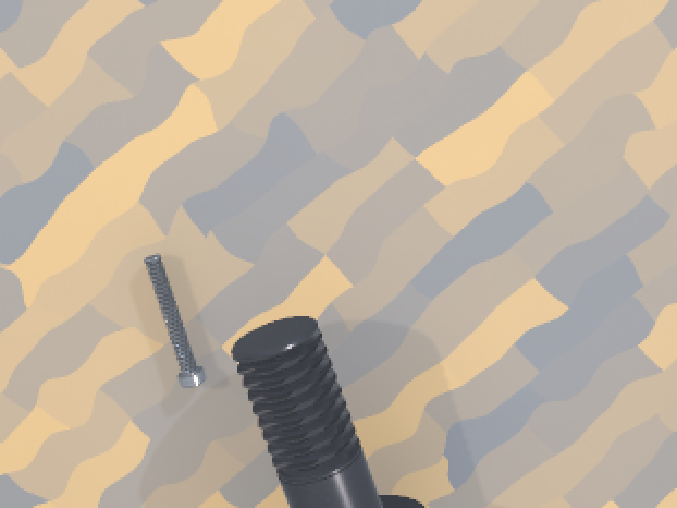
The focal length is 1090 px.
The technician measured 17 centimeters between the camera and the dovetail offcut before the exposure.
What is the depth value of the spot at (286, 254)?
24.4 centimeters

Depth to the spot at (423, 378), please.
25.2 centimeters

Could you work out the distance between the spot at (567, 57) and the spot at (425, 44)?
3 centimeters

